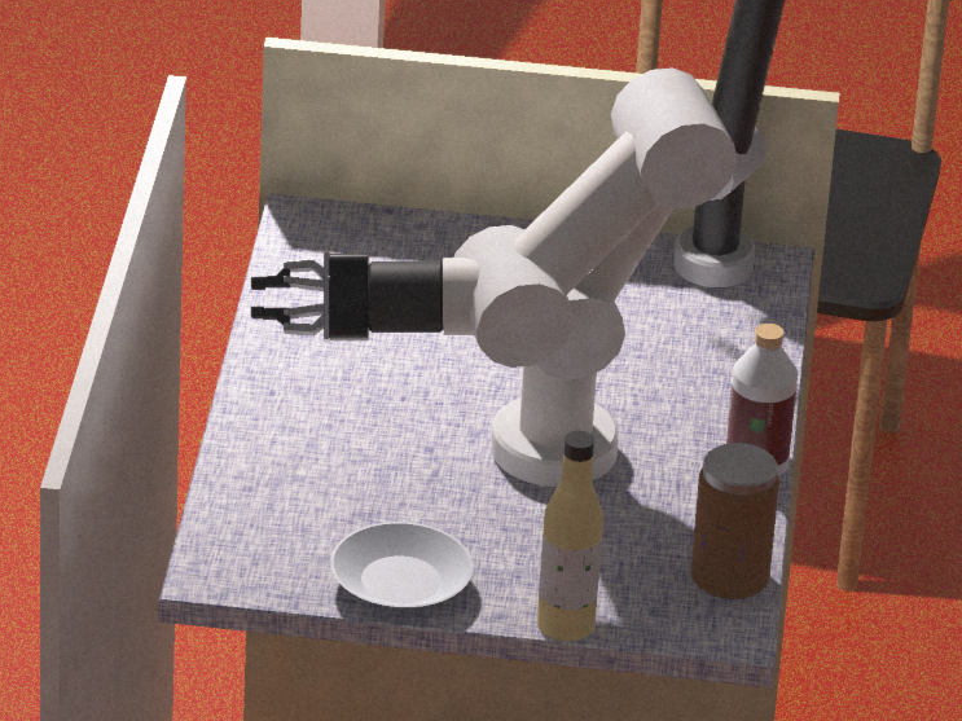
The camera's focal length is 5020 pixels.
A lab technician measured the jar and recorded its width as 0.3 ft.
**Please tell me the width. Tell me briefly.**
0.3 ft

